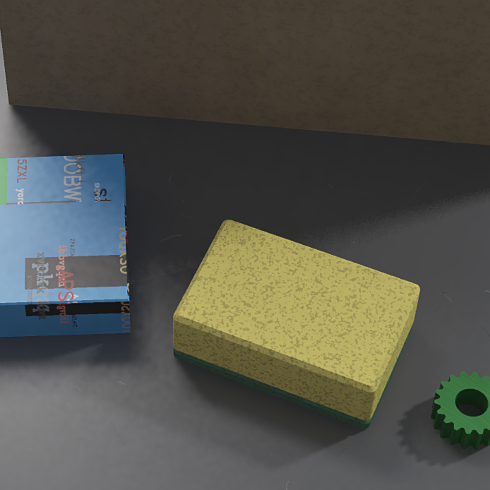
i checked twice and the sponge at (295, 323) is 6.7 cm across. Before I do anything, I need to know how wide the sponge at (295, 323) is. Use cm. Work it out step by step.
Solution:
True size: about 6.7 cm, as given
So the width is 6.7 cm.
